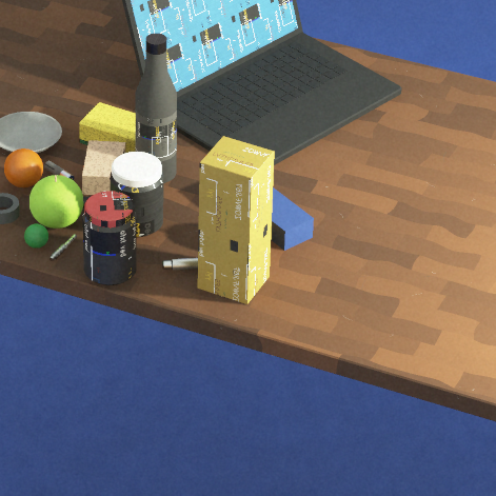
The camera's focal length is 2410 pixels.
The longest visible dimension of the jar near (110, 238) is 0.13 m.
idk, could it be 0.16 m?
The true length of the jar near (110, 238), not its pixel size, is 0.13 m.
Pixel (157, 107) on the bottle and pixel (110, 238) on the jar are 0.25 m apart.
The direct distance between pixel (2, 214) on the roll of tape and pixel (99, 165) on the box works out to 0.17 m.
